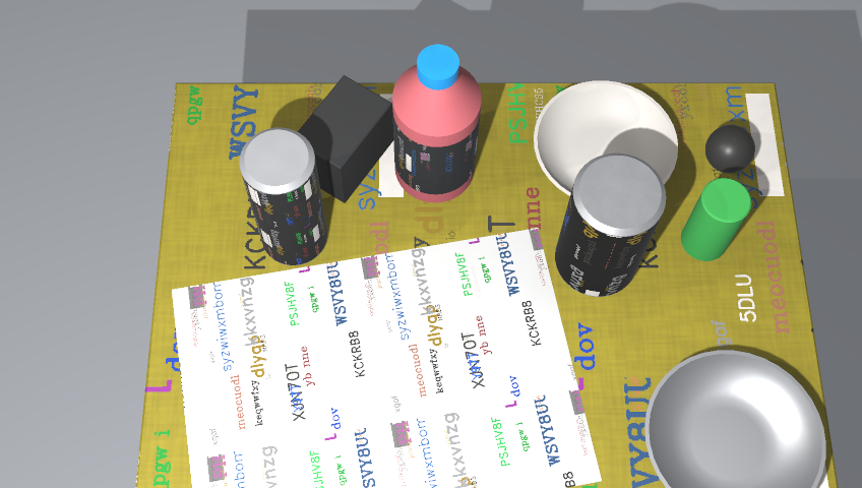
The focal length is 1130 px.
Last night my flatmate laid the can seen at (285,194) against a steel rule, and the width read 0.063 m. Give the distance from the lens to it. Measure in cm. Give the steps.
Actual size ~ 6.3 cm (as stated)
Opposite edges: (251, 206), (319, 186)
Size in pixels = sqrt((319 - 251)**2 + (206 - 186)**2) = 71 px
Distance = focal length * actual size / size in pixels = 1130 * 6.3 / 71 = 100.3 cm
